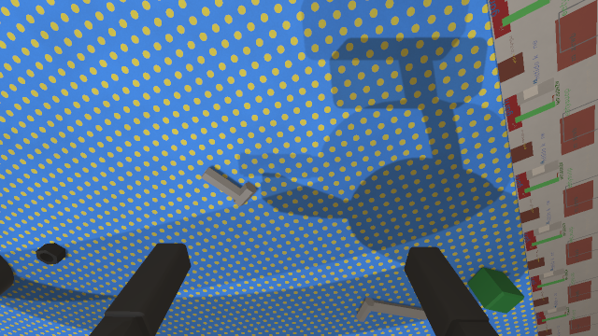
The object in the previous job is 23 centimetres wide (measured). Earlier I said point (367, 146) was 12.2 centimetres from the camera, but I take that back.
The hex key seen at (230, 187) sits 16.6 centimetres from the camera.
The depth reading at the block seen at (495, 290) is 19.1 centimetres.
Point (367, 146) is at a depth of 15.8 centimetres.
